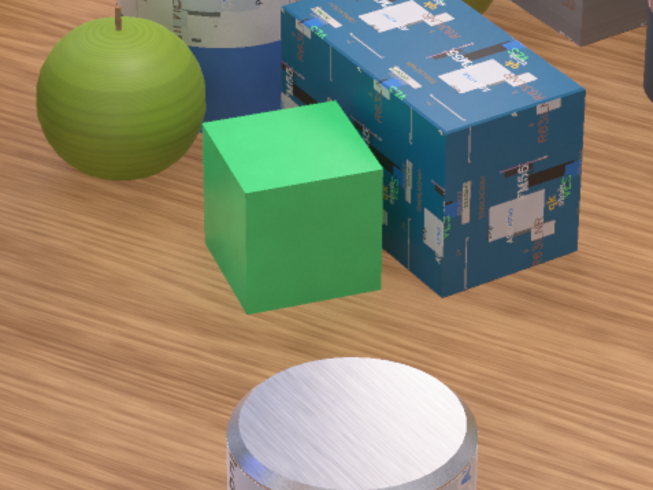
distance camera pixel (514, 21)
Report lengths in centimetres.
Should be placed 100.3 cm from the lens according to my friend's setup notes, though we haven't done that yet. around 140 cm
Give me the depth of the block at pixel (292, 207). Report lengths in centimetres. around 118.6 cm
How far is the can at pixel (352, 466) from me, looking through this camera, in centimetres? around 106.6 cm
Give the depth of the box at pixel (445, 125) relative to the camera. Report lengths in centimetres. around 117.9 cm
